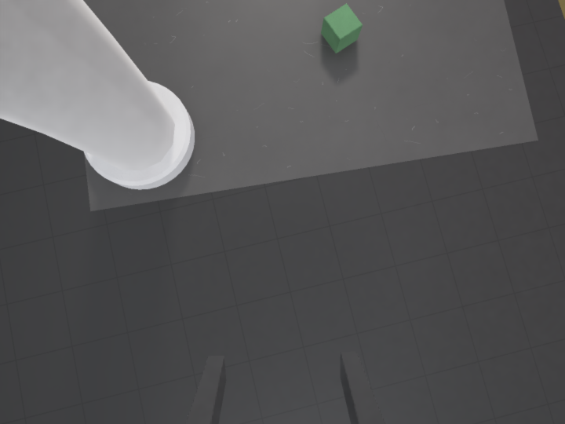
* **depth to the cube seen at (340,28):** 33 centimeters
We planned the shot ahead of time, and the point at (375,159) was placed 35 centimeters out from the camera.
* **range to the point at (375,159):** 35 centimeters
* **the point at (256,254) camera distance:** 34 centimeters
